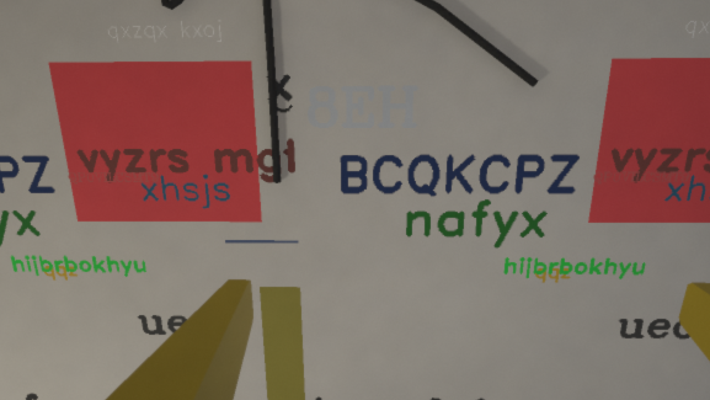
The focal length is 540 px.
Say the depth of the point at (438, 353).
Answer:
The point at (438, 353) sits 12.7 inches from the camera.
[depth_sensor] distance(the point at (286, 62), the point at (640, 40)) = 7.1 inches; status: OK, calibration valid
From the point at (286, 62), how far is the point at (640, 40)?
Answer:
Going straight from the point at (286, 62) to the point at (640, 40) covers 7.1 inches.
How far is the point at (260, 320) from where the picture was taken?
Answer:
In camera coordinates, the point at (260, 320) has a depth of 12.9 inches.
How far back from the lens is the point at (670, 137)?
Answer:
Seen from the camera, the point at (670, 137) lies at a depth of 11.3 inches.
